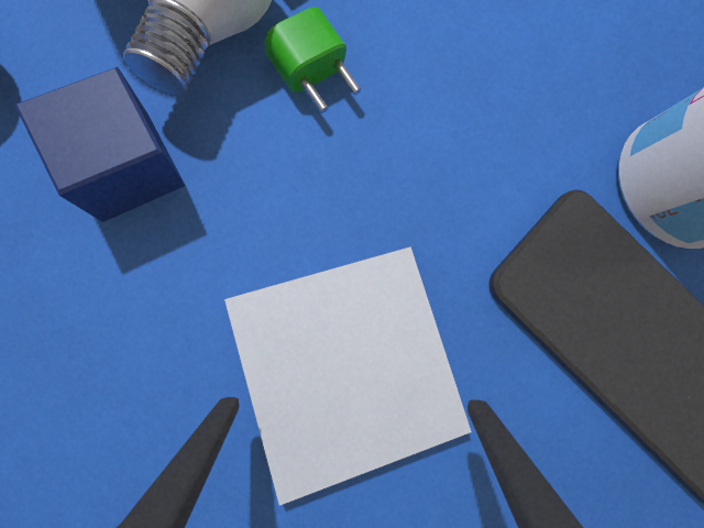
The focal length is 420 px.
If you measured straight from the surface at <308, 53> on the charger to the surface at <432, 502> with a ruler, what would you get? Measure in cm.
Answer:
20.6 cm.
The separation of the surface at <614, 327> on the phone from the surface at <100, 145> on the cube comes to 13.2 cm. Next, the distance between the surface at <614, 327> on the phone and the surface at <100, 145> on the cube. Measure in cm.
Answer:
13.2 cm.
